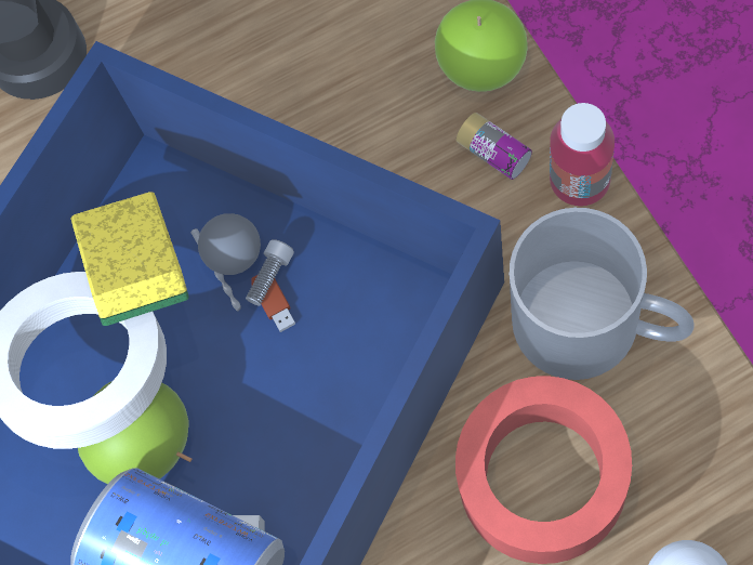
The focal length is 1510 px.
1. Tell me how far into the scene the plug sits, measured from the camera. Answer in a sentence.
In camera coordinates, the plug has a depth of 105 cm.
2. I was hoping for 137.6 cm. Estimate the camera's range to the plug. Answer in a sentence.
The camera is separated from the plug by 105 cm.
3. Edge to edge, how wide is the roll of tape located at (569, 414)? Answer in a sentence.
Edge to edge, the roll of tape located at (569, 414) spans 11.2 cm.
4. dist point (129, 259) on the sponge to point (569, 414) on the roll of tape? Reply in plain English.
Straight-line distance, point (129, 259) on the sponge to point (569, 414) on the roll of tape: 29.9 cm.
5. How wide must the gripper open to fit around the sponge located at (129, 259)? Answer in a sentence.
The width of the sponge located at (129, 259) is 5.5 cm.
